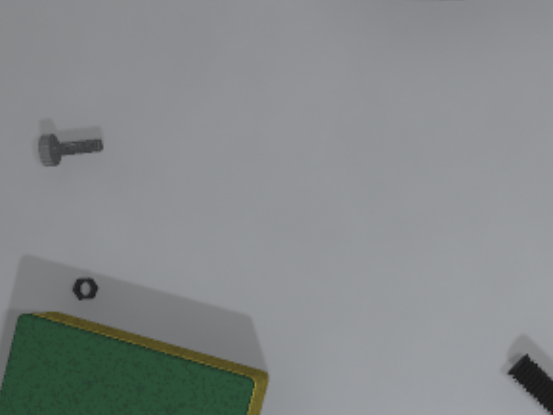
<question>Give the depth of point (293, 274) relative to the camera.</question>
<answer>17.8 in</answer>
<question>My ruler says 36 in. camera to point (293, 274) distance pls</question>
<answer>36 in</answer>
